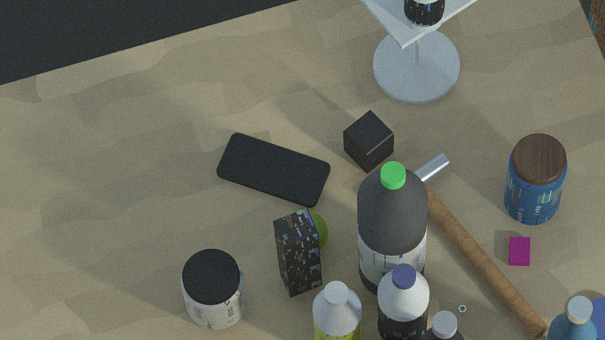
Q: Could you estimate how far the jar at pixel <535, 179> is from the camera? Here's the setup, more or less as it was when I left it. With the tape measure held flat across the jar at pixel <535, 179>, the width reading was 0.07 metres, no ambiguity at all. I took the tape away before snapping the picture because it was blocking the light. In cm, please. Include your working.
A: Actual size ≈ 7.0 cm (your figure)
Opposite edges: (507, 174), (563, 183)
Size in pixels = √((563 − 507)² + (183 − 174)²) = 57 px
Focal length ≈ 1840 px
Depth = focal length × actual size ÷ size in pixels = 1840 × 7.0 ÷ 57 = 226.0 cm
